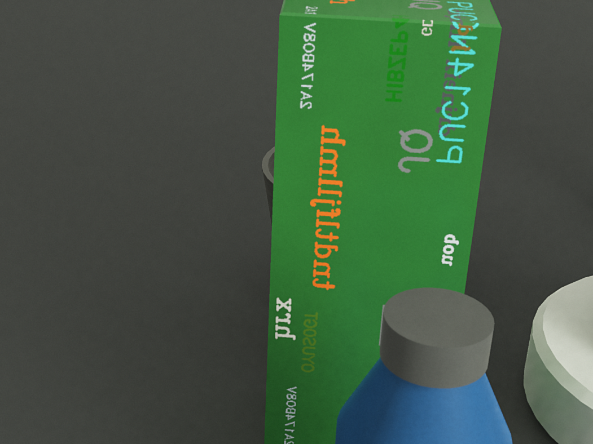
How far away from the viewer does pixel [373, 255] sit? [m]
0.338
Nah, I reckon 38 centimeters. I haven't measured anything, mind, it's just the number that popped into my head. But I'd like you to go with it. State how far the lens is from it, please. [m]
0.338
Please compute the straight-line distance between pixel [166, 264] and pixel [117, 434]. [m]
0.144
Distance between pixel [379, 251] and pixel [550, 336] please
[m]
0.135
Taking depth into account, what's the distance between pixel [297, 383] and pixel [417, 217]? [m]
0.08
